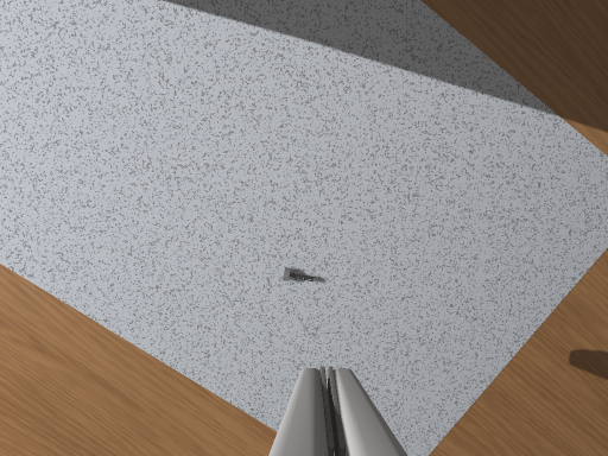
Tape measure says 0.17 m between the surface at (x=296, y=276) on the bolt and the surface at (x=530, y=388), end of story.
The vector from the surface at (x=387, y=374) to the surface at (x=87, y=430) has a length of 0.194 m.
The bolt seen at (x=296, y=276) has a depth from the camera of 0.216 m.
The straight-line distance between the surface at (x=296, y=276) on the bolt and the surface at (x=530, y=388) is 0.17 m.
